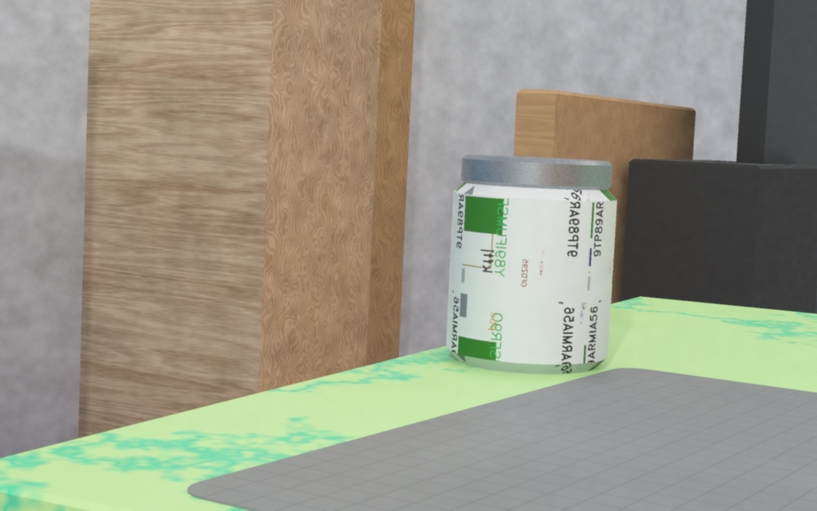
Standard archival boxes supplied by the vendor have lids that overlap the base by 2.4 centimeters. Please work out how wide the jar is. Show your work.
Distance: about 74.4 cm
Edges: (450, 261), (612, 269)
Size in the image = sqrt((612 - 450)^2 + (269 - 261)^2) = 162 px
Focal length: about 1430 px
Real size = distance * size in the image / focal length = 74.4 * 162 / 1430 = 8.4 cm
